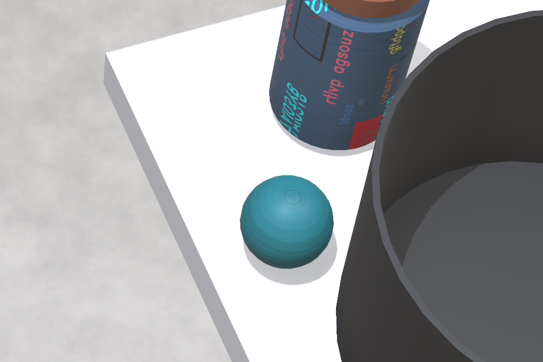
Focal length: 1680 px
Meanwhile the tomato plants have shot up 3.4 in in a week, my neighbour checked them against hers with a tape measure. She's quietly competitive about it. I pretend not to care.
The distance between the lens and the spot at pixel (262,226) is 29.6 in.
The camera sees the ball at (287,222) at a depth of 29.5 in.
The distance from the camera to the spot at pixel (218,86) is 32.8 in.
